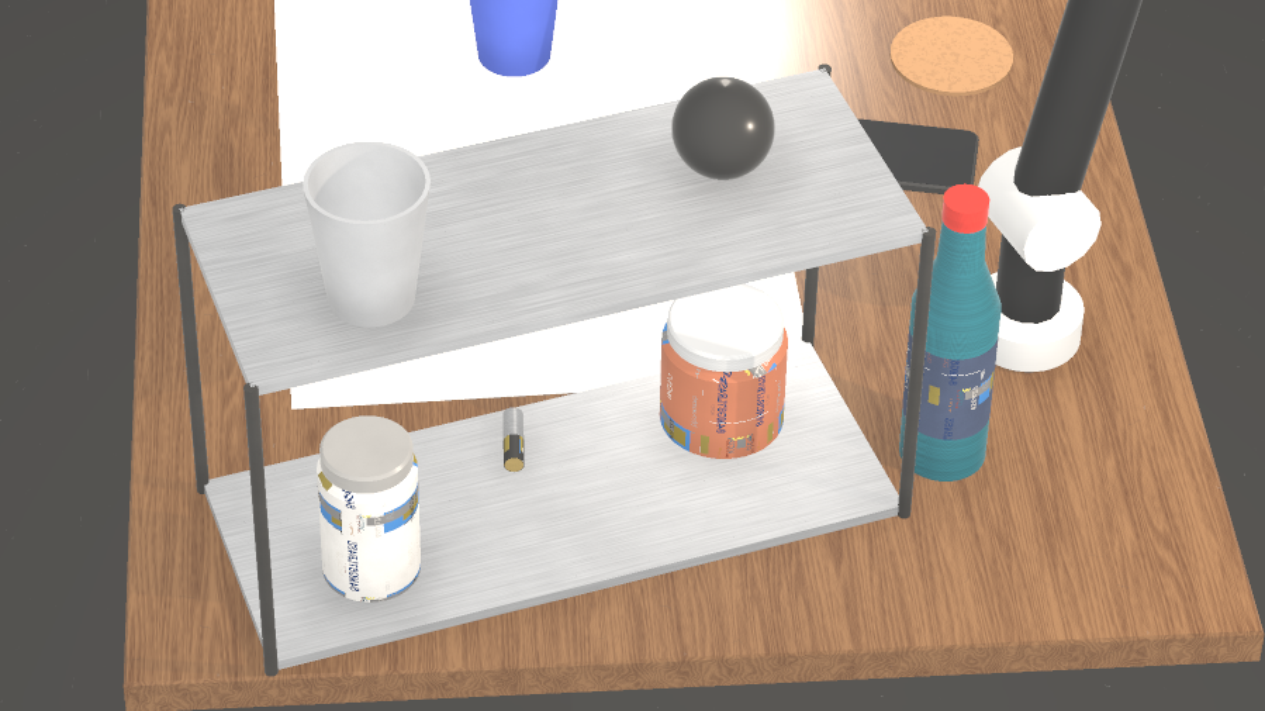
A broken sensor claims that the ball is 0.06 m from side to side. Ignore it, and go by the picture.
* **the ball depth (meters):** 2.32
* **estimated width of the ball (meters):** 0.07
